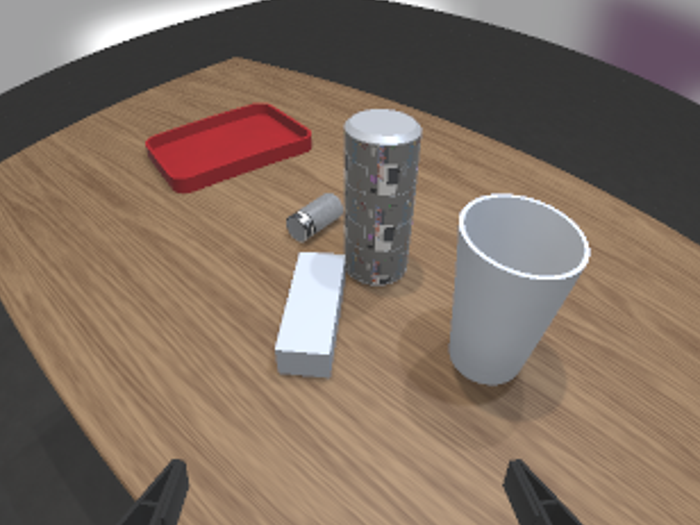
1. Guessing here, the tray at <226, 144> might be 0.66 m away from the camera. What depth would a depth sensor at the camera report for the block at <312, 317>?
0.342 m
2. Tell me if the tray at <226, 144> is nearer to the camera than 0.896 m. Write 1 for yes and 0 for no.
1
